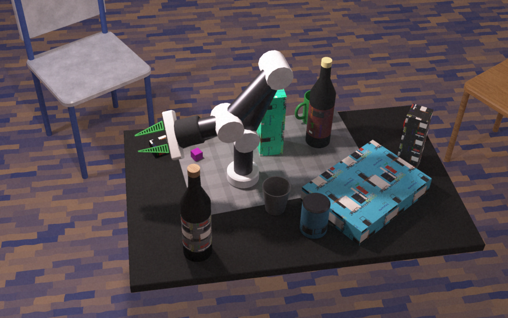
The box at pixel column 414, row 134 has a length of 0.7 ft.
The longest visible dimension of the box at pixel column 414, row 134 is 0.7 ft.
